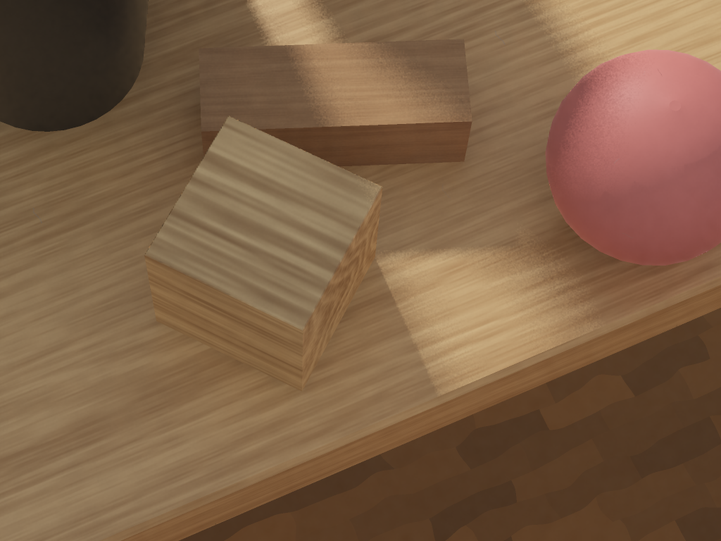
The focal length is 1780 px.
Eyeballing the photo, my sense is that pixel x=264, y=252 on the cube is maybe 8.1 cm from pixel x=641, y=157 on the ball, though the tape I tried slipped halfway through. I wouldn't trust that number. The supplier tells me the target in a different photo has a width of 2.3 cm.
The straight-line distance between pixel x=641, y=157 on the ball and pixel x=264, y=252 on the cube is 11.3 cm.
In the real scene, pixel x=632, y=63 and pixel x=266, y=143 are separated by 11.3 cm, point to point.
